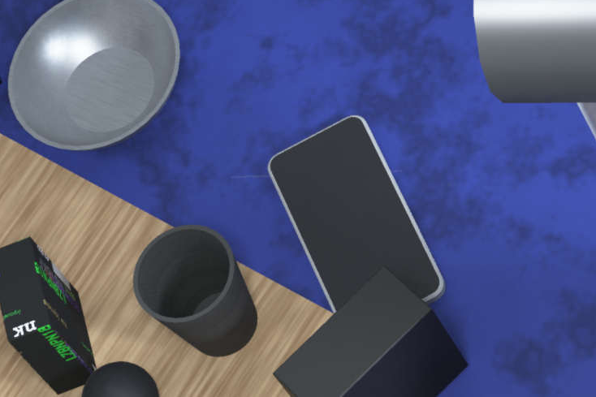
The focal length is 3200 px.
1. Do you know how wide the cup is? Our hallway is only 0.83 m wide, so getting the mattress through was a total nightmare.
0.09 m
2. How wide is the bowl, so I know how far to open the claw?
0.12 m
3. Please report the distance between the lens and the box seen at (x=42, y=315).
1.96 m
